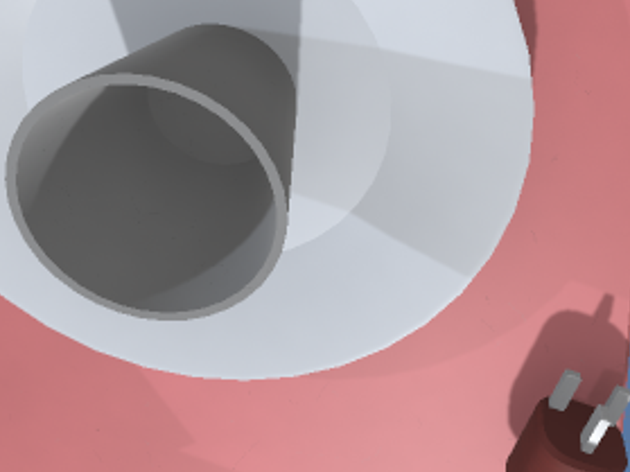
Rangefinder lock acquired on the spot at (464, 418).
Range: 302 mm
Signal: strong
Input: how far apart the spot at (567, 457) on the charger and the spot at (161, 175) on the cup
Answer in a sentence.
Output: Between the spot at (567, 457) on the charger and the spot at (161, 175) on the cup, the distance is 146 mm.
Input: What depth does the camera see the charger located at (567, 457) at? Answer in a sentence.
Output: The scene depth at the charger located at (567, 457) is 266 mm.
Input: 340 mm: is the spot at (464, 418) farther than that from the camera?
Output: no
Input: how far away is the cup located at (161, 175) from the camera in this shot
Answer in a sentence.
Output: The camera is separated from the cup located at (161, 175) by 247 mm.
